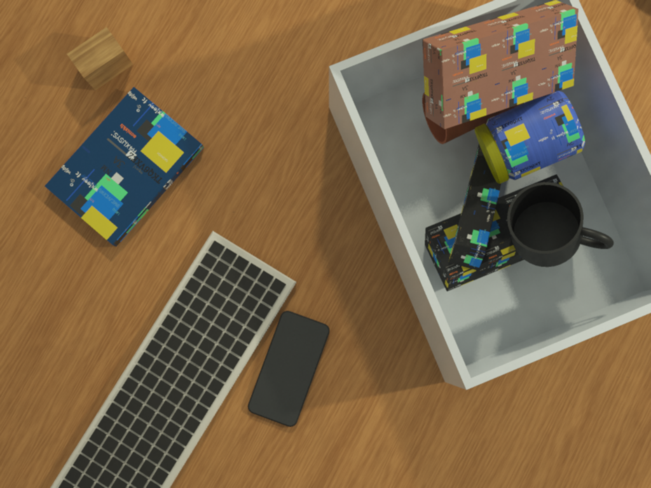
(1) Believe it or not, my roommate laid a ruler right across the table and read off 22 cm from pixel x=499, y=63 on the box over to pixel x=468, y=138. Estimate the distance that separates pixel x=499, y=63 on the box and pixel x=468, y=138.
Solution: 22 cm
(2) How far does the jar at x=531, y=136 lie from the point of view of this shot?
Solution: 99.9 cm
